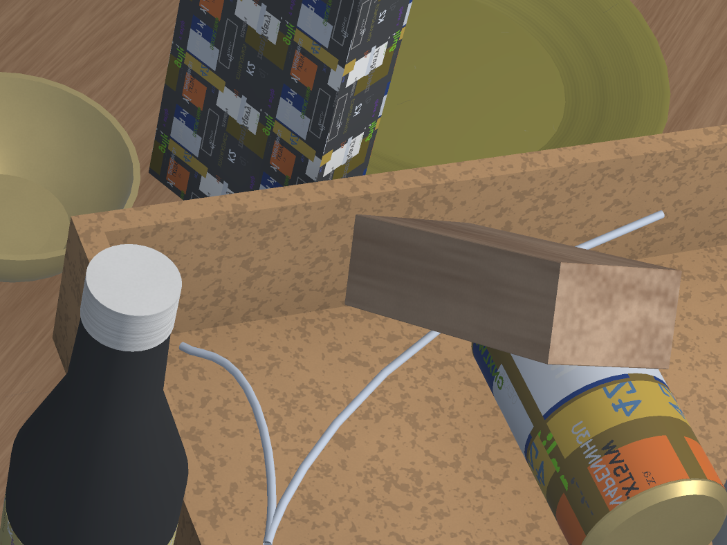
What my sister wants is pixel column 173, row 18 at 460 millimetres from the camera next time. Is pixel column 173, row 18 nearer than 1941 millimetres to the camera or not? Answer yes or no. Yes
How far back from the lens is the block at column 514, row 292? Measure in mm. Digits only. 927
